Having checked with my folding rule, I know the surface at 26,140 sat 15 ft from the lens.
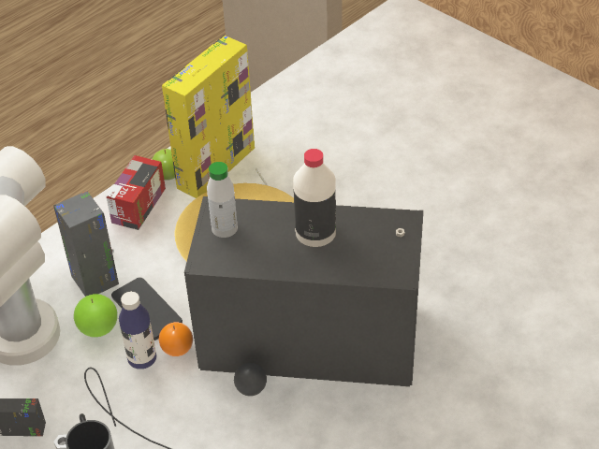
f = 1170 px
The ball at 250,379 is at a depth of 8 ft.
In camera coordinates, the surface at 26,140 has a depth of 15 ft.
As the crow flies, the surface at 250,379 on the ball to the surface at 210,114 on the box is 2 ft.
